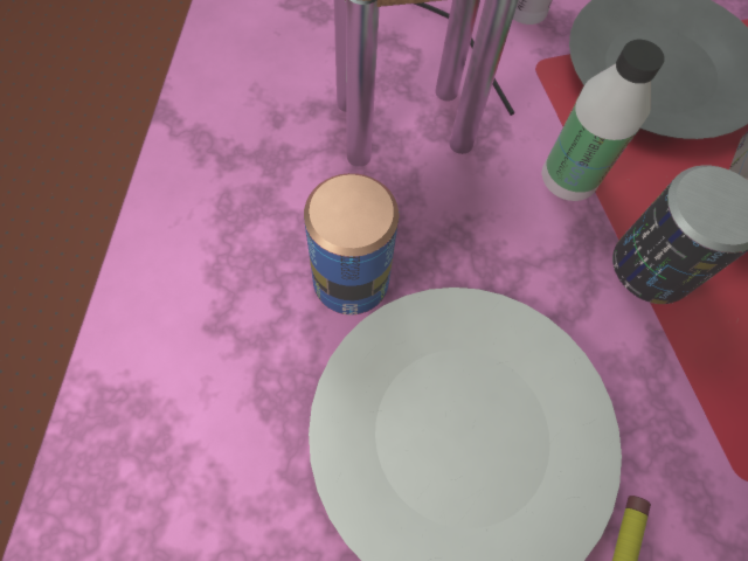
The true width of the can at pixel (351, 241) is 60 mm.
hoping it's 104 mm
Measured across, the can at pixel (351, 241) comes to 60 mm.
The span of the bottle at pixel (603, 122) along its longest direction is 158 mm.
